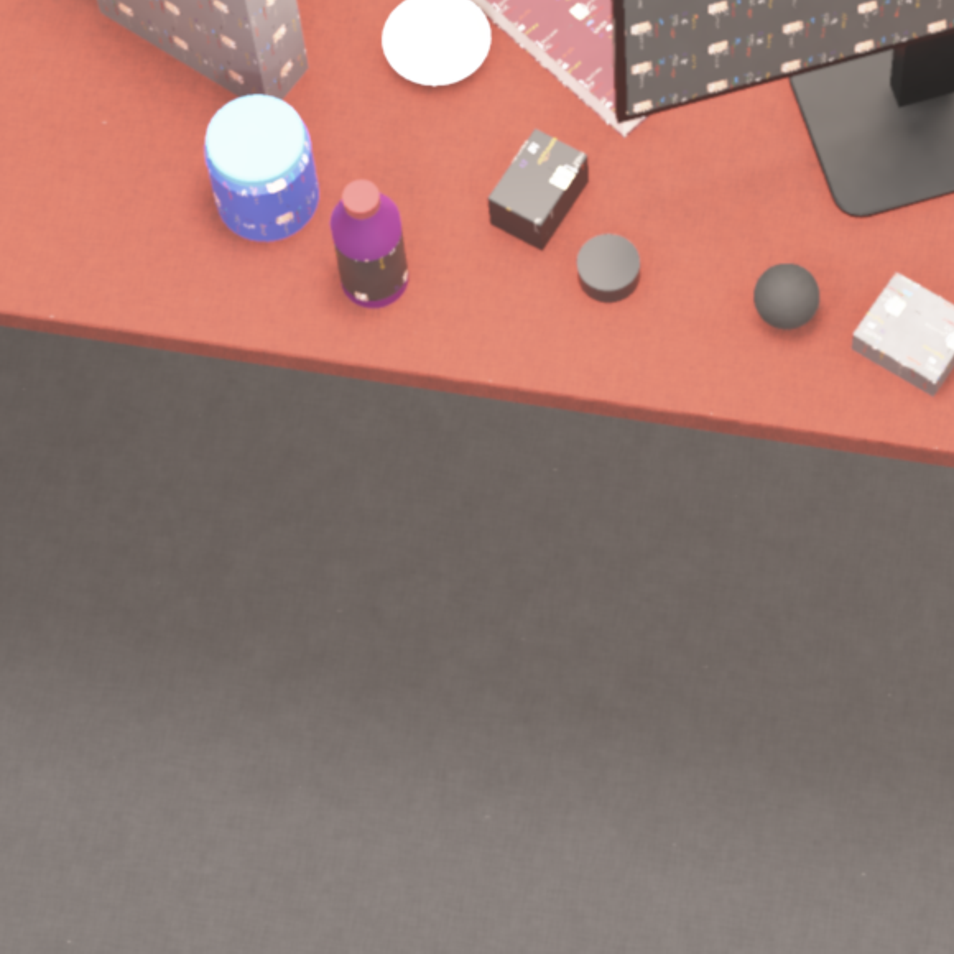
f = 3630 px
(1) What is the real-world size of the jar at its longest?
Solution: It's about 0.13m long.
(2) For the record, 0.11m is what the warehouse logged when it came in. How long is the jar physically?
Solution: 0.11m end to end.
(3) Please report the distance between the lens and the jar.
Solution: The depth is 2.59m.
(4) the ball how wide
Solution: 0.05m
